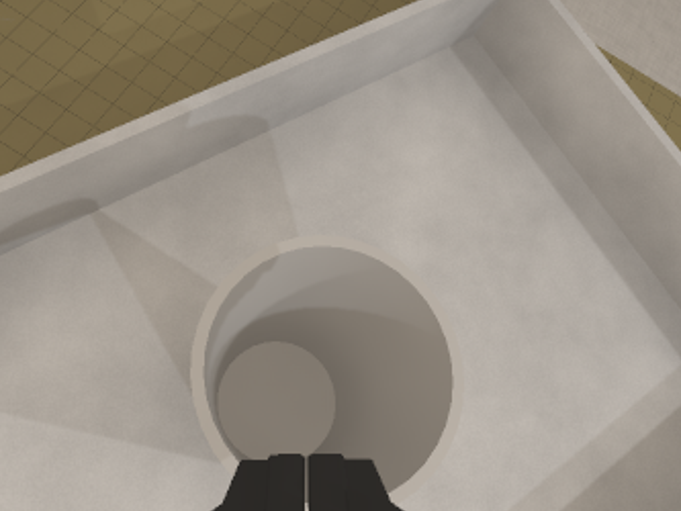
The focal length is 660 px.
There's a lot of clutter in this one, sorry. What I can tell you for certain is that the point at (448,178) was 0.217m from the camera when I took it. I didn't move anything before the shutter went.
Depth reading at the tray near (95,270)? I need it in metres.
0.177m

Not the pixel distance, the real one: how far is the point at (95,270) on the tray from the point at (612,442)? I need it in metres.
0.159m

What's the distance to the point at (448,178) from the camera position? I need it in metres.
0.217m

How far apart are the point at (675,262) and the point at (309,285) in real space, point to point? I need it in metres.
0.133m

